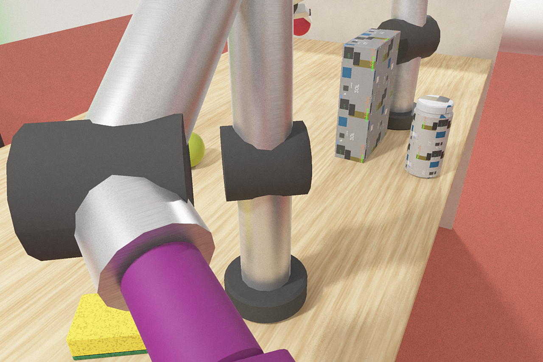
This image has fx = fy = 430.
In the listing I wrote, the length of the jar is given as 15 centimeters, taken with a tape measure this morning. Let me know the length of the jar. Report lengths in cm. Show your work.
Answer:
Real size ≈ 15.0 cm (your figure)
No estimate is needed, so the answer is 15.0 cm.
